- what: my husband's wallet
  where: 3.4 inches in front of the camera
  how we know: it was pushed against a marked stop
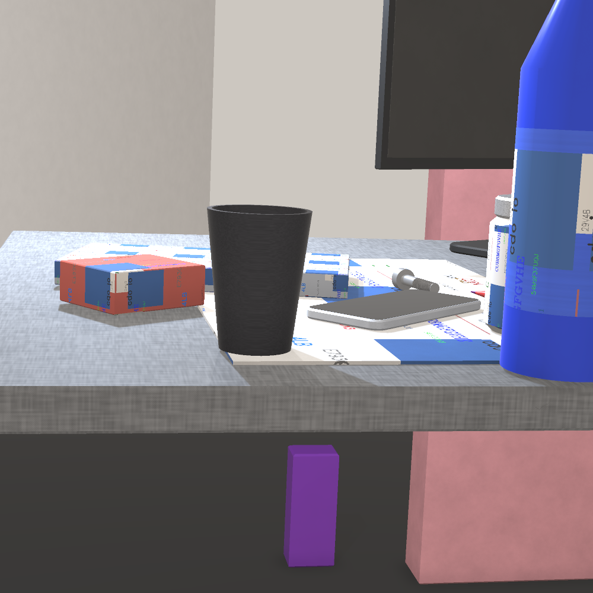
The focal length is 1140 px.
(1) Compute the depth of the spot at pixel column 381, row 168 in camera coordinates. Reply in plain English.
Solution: The camera sees the spot at pixel column 381, row 168 at a depth of 44.4 inches.
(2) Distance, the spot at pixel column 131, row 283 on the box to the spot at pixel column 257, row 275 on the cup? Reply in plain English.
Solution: The direct distance between the spot at pixel column 131, row 283 on the box and the spot at pixel column 257, row 275 on the cup works out to 6.6 inches.
